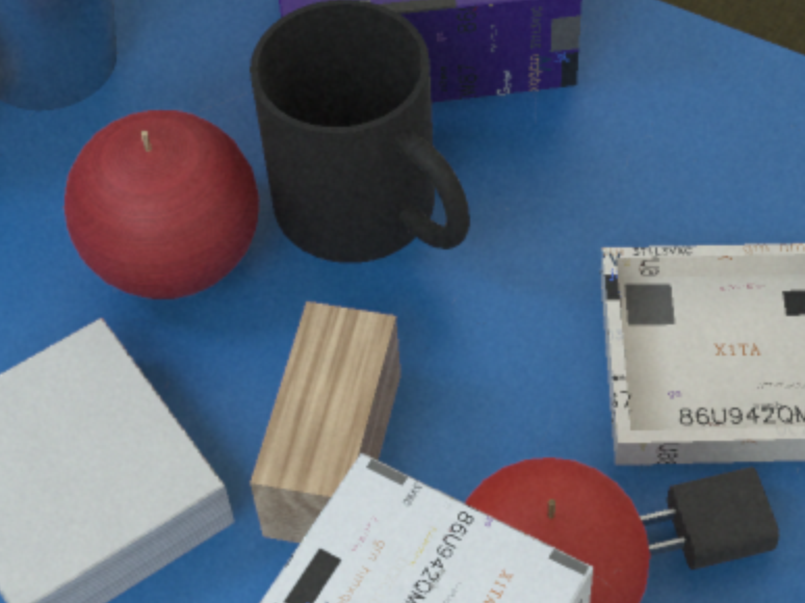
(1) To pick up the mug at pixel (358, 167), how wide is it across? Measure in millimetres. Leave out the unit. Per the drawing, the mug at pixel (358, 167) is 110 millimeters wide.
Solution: 110
